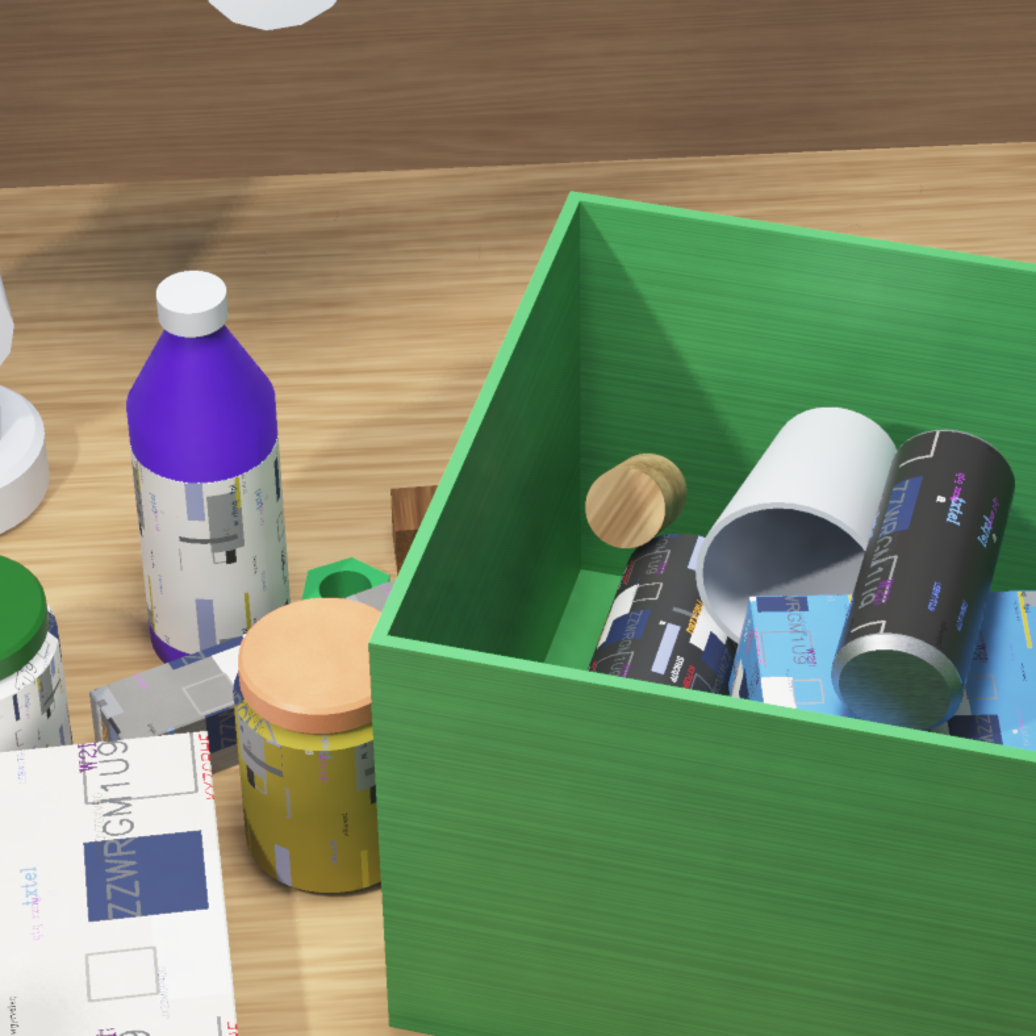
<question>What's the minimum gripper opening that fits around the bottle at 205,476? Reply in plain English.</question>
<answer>roughly 6 centimeters</answer>
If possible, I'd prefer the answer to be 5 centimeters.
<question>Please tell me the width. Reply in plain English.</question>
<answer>Around 6 centimeters across.</answer>
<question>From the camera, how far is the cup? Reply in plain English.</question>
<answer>It's about 164 centimeters away.</answer>
